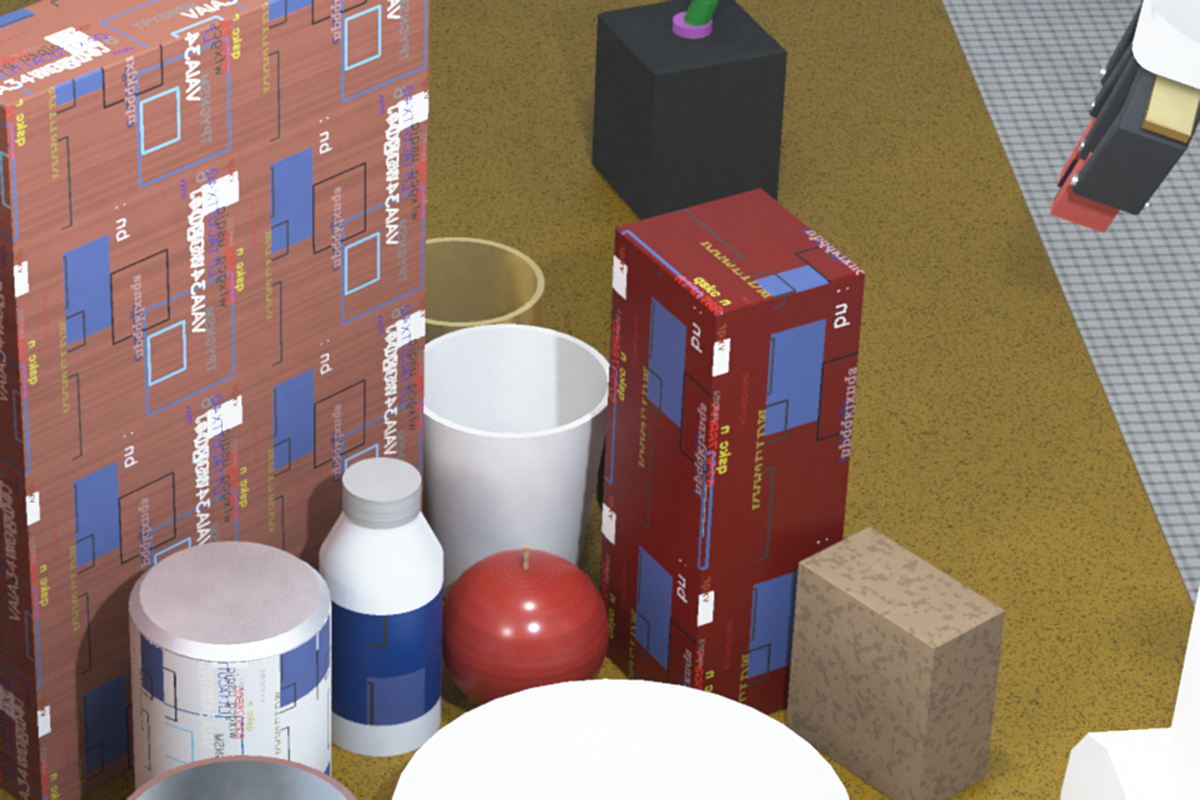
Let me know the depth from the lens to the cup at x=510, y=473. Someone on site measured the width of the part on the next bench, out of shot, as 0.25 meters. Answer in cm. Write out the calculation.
Actual size ≈ 7.1 cm
Opposite edges: (424, 461), (599, 463)
Size in pixels = sqrt((599 - 424)^2 + (463 - 461)^2) = 175 px
Focal length ≈ 3890 px
Depth = focal length * actual size / size in pixels = 3890 * 7.1 / 175 = 157.8 cm
